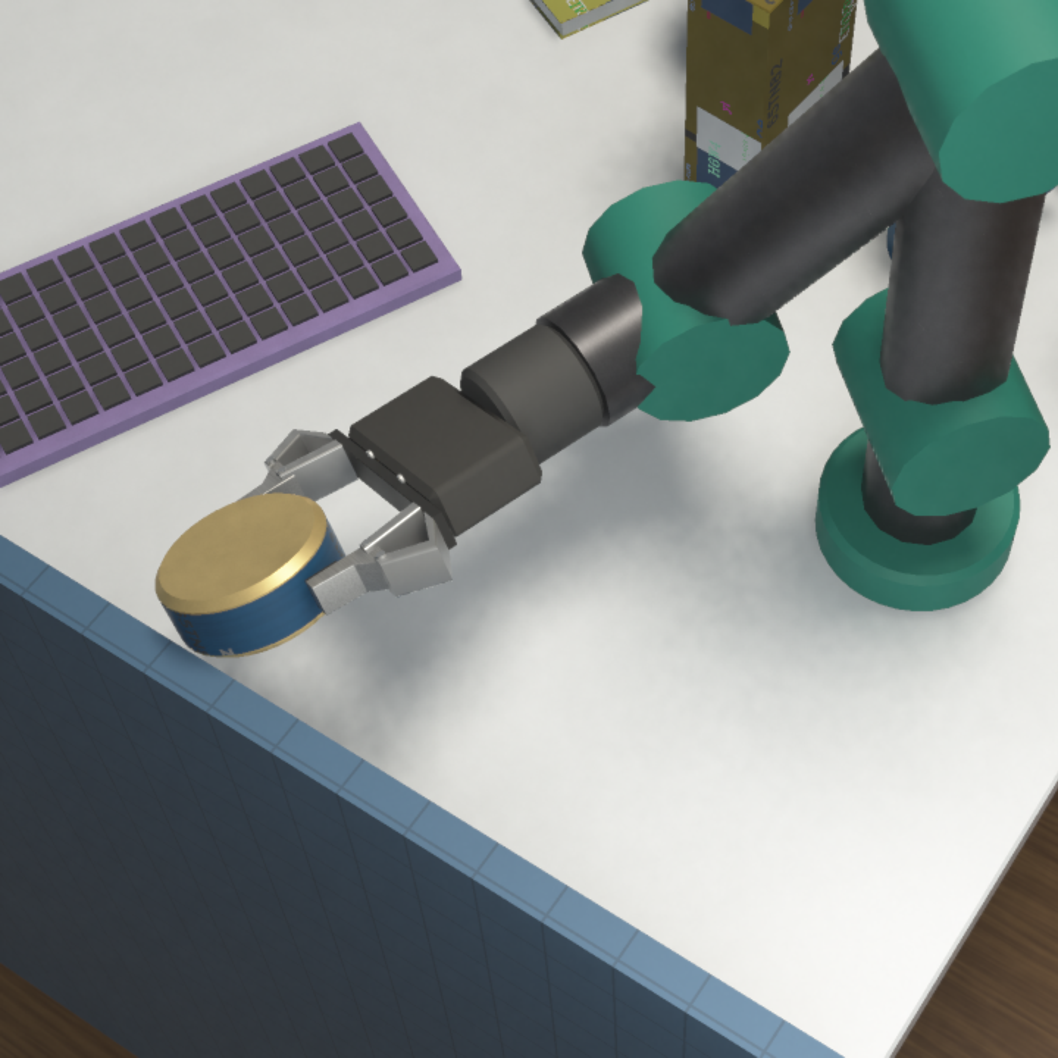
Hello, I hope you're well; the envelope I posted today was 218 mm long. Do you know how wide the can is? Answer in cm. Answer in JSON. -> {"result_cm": 8.2}
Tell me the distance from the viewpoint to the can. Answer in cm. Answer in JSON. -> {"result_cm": 99}
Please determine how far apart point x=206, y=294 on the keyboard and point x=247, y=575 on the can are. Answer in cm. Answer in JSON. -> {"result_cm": 30.7}
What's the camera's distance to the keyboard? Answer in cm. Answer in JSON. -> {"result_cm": 124.4}
